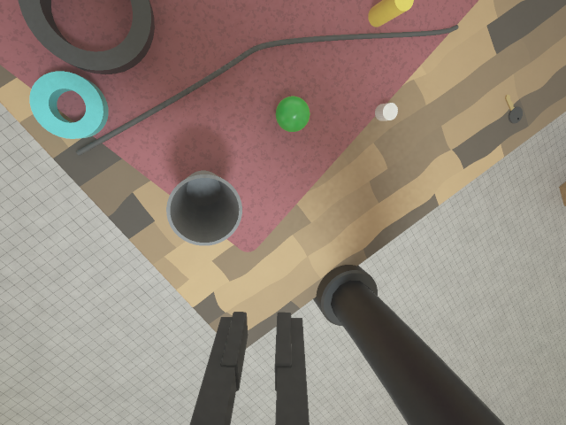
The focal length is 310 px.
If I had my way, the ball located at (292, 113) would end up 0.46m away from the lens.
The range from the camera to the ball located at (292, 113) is 0.34m.
